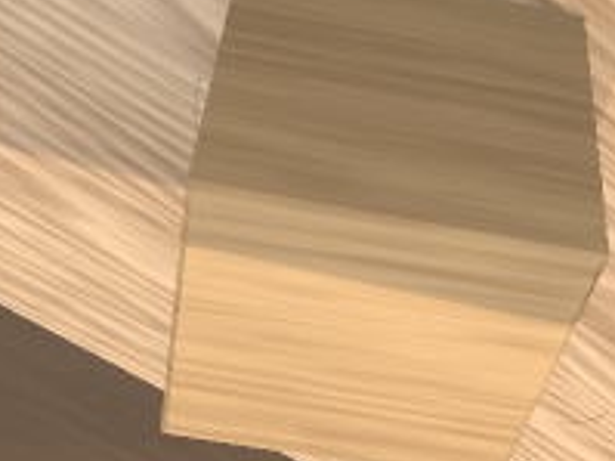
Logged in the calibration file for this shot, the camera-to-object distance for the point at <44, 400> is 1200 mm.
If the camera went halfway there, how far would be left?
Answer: 600 mm
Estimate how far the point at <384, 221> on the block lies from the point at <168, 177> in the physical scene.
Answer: 64 mm
